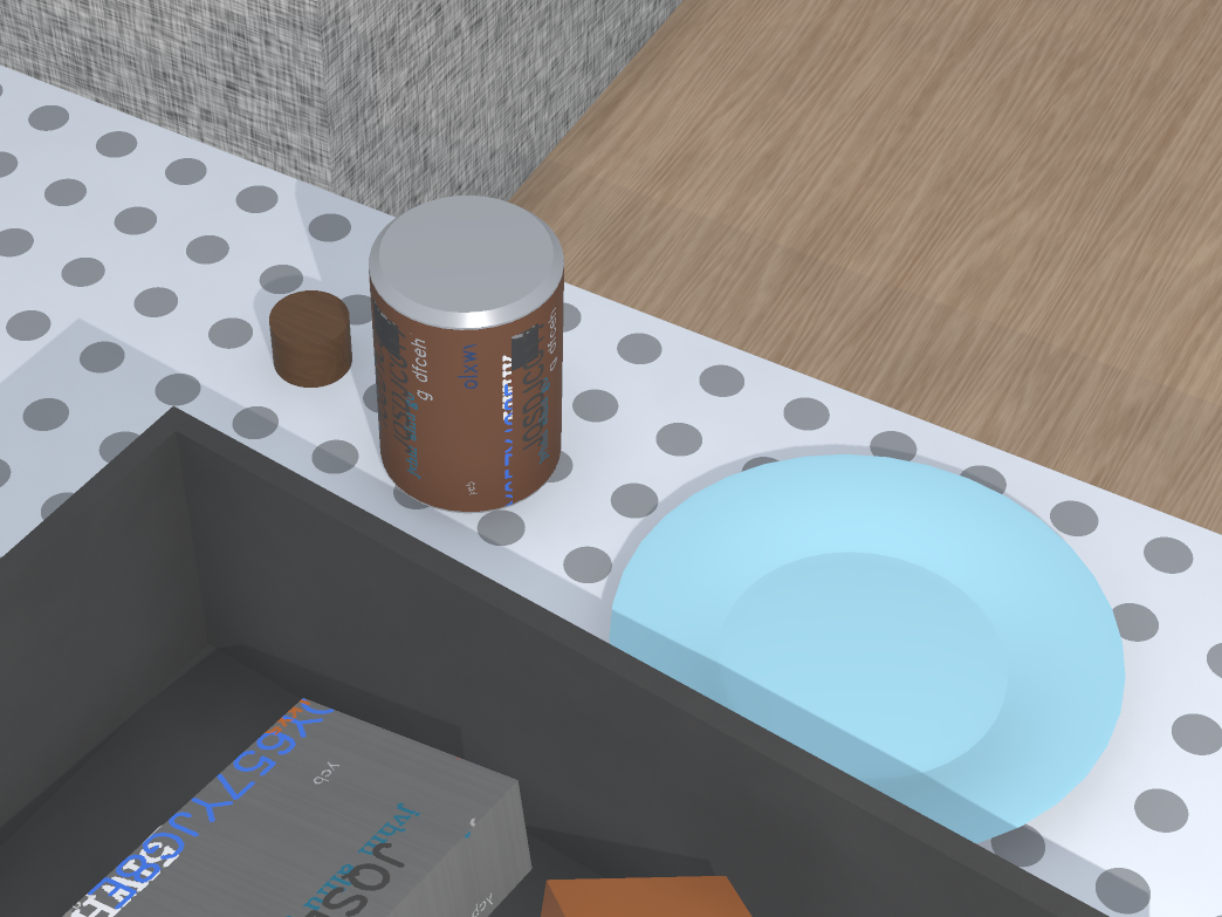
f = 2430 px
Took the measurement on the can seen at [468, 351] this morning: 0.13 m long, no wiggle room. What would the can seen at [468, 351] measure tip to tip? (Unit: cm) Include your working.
Actual size ≈ 13.0 cm (given)
No estimate is needed, so the answer is 13.0 cm.
